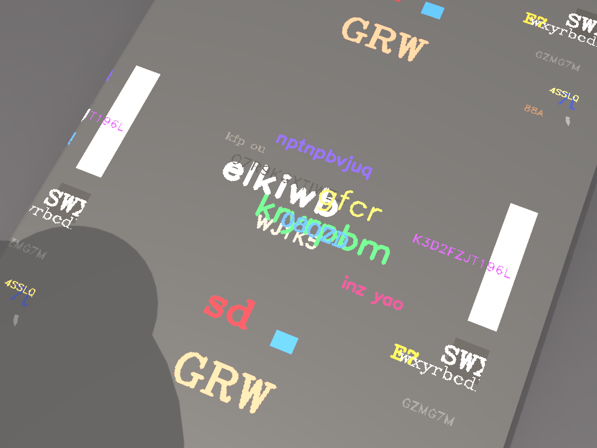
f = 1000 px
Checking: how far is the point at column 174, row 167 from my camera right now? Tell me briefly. Estimated at 28.8 cm.
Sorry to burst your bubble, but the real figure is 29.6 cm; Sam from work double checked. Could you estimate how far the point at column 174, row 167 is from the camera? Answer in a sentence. The camera is 29.6 cm from the point at column 174, row 167.
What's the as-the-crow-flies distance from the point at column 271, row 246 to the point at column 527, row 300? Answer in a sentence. I get 7.3 cm.
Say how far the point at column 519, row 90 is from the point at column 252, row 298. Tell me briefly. Straight line: 10.7 cm.
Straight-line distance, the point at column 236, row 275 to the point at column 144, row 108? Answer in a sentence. It comes to 6.2 cm.
